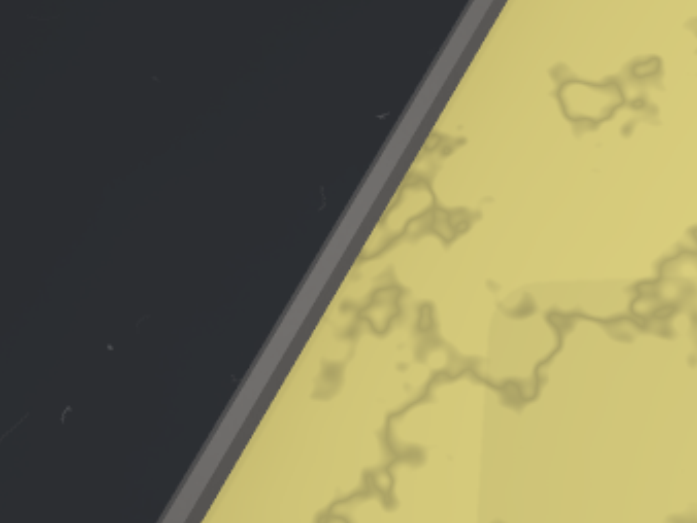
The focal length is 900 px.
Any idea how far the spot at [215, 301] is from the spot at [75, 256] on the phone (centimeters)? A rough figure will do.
2 cm.
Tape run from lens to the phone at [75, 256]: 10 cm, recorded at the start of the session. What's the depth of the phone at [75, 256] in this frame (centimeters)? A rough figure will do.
10 cm.
